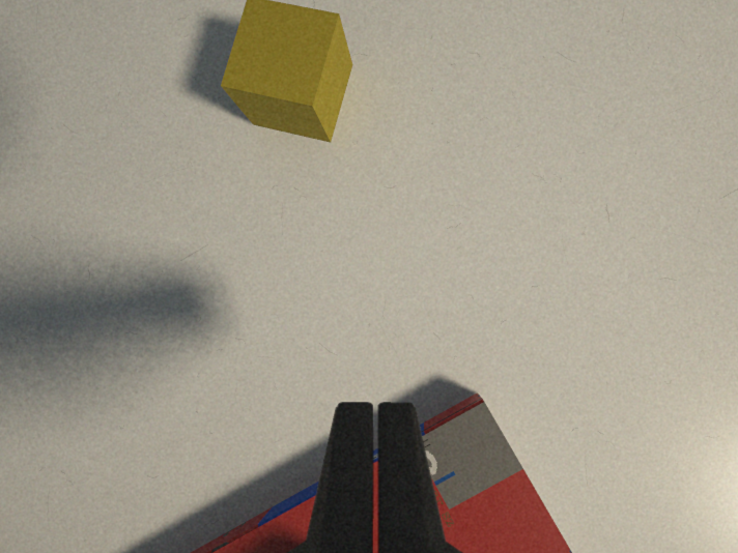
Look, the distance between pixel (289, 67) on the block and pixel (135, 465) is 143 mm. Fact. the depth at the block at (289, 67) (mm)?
152 mm.
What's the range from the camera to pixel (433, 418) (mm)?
163 mm.
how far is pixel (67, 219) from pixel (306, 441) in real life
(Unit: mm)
121 mm.
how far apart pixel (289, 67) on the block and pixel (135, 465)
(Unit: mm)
143 mm.
